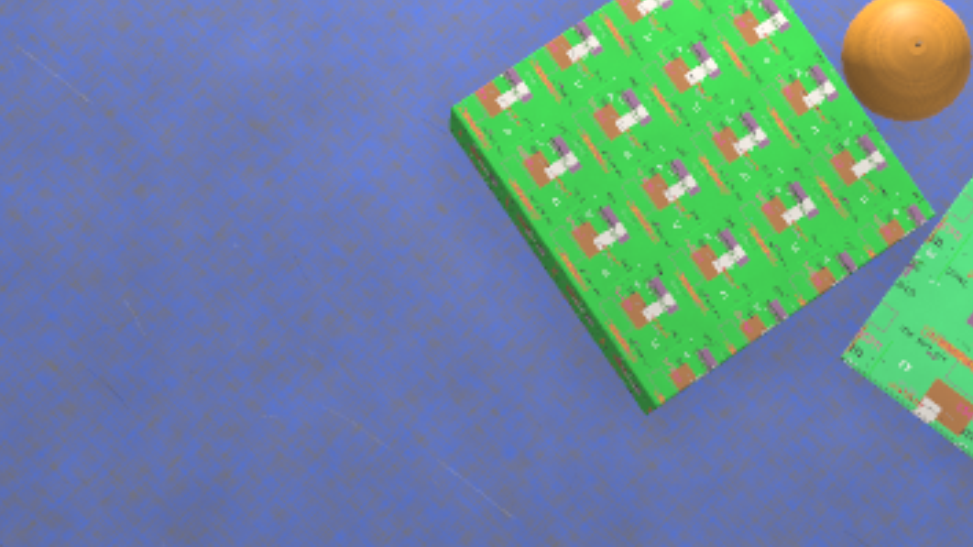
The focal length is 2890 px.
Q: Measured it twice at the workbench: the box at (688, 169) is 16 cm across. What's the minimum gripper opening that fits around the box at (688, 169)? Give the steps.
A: Physical size = 16.0 cm, as given
Answer: 16.0 cm
